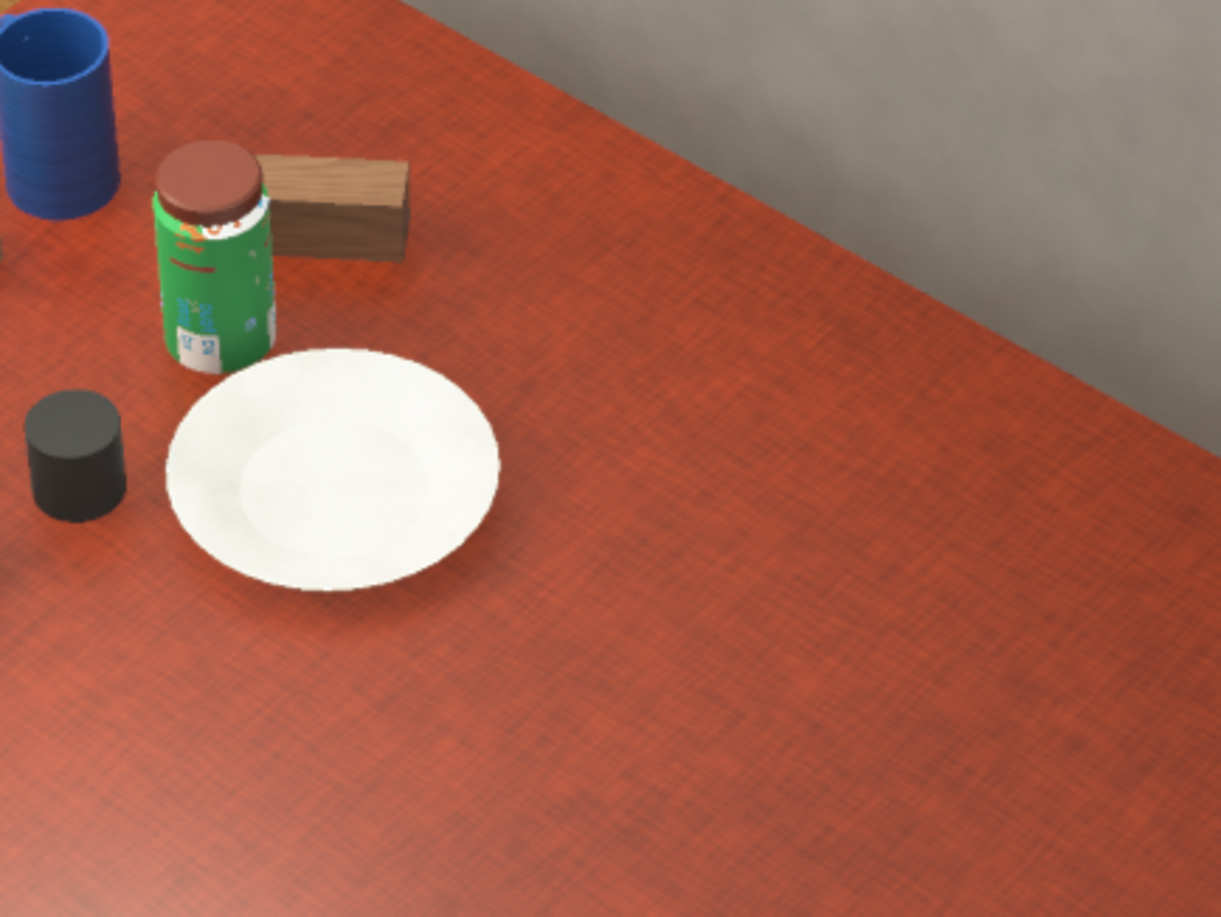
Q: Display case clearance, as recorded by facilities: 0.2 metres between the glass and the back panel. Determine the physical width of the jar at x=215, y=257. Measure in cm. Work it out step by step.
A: Depth ≈ 240.8 cm
Endpoints: (159, 260), (272, 253)
Span in the image = √((272 − 159)² + (260 − 253)²) = 113 px
Focal length ≈ 4370 px
Physical span = depth × span in the image / focal length = 240.8 × 113 / 4370 = 6.2 cm
